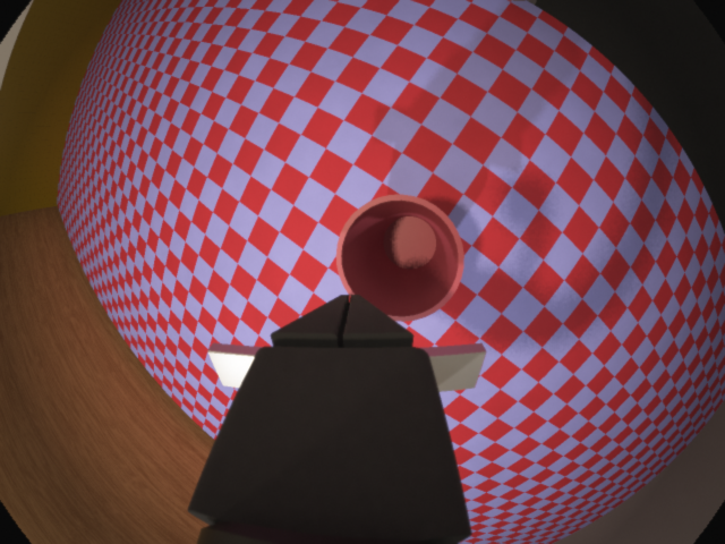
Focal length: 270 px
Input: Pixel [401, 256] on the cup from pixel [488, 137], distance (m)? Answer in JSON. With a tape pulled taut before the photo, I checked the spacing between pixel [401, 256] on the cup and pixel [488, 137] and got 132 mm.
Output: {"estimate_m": 0.132}
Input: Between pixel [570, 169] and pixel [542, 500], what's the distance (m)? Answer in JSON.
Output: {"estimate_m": 0.51}
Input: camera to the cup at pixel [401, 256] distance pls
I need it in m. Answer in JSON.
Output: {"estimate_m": 0.231}
